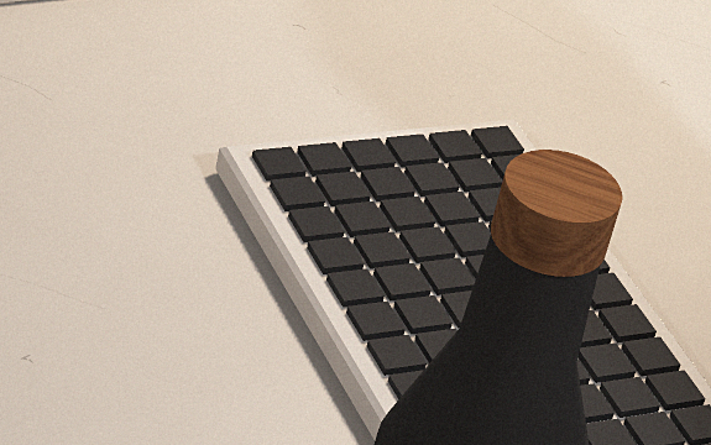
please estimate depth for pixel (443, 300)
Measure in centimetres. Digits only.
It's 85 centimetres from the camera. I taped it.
85
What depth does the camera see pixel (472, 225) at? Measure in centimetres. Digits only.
88.4
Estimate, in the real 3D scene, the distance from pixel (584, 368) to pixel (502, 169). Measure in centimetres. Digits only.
10.5
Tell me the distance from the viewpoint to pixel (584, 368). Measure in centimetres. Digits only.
83.3
